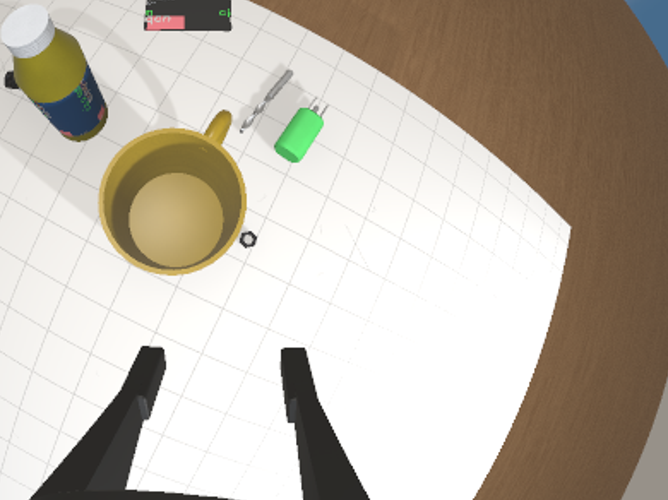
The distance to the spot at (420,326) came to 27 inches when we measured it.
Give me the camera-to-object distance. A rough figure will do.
27 inches
